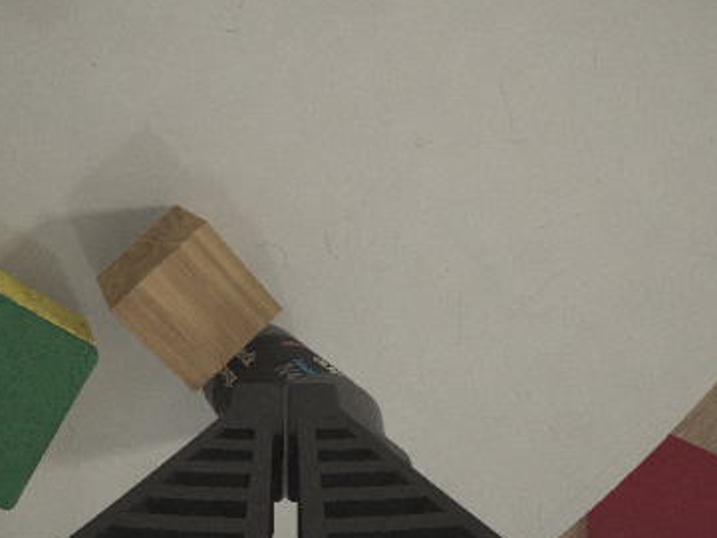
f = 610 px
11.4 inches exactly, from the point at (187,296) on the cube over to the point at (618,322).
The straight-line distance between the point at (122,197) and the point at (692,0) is 15.3 inches.
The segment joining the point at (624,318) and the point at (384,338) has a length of 7.4 inches.
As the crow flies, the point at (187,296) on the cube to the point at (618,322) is 11.4 inches.
